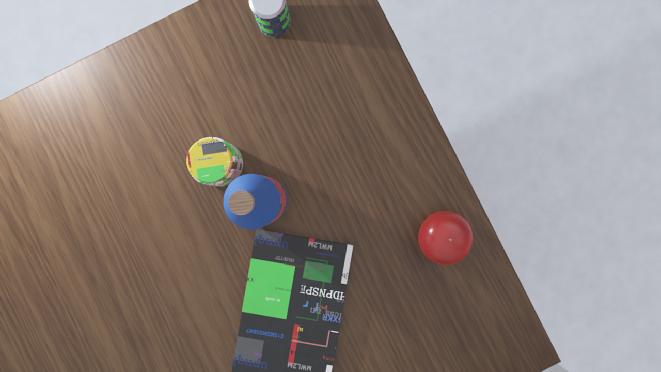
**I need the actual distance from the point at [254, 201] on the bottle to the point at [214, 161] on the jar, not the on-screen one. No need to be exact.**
18cm

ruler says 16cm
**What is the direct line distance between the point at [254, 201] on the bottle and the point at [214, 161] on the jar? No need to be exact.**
16cm

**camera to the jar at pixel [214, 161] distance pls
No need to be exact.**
91cm

